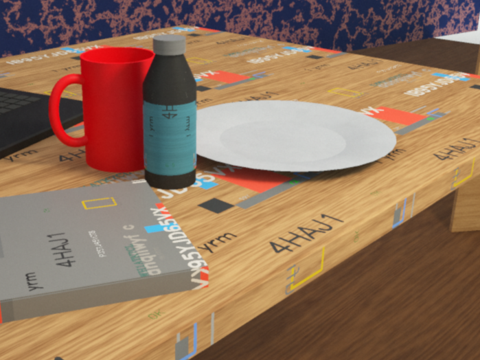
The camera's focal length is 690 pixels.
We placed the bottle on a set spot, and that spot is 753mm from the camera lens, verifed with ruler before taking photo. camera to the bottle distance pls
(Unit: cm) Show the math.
Depth ≈ 75.3 cm (given)
Answer: 75.3 cm
